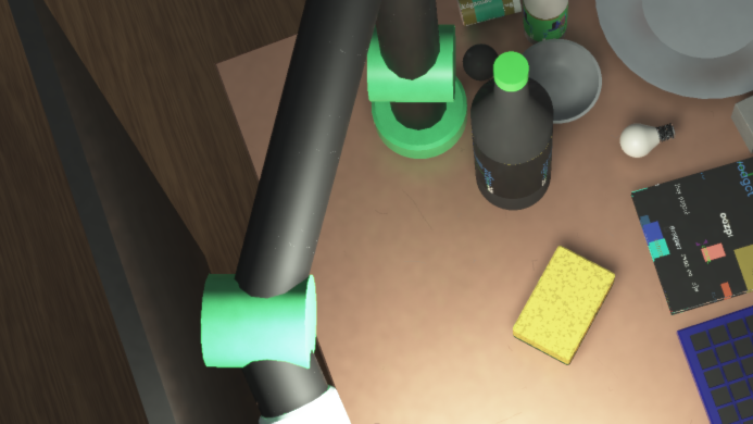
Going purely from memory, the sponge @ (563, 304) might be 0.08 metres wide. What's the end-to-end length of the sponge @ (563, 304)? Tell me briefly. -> Along its longest axis, the sponge @ (563, 304) measures 0.1 metres.
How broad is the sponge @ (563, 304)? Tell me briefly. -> The physical width of the sponge @ (563, 304) comes out to 0.06 metres.
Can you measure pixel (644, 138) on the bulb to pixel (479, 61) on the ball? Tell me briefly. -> Pixel (644, 138) on the bulb and pixel (479, 61) on the ball are 0.18 metres apart.
